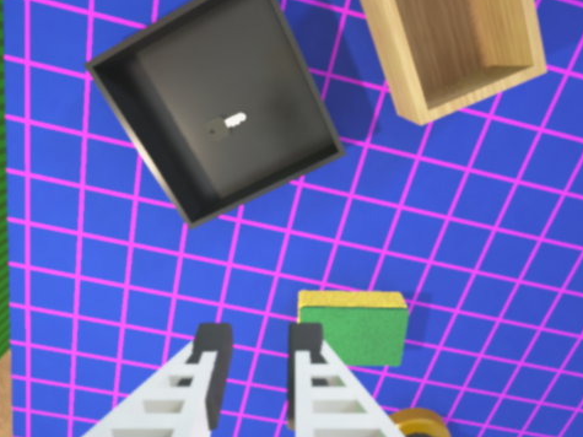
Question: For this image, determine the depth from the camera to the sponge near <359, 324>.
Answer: about 0.407 m

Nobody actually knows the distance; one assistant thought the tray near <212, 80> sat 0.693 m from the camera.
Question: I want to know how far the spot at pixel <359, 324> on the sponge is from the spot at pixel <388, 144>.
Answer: about 0.183 m

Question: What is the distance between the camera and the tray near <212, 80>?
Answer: about 0.351 m

